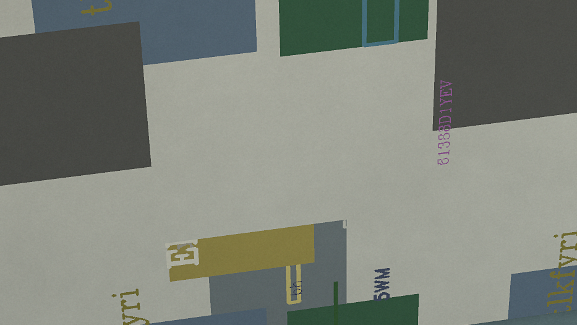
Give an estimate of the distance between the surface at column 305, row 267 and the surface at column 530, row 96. 7.8 cm
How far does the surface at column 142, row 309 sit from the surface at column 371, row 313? 6.5 cm
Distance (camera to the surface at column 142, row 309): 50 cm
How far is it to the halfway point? 25 cm
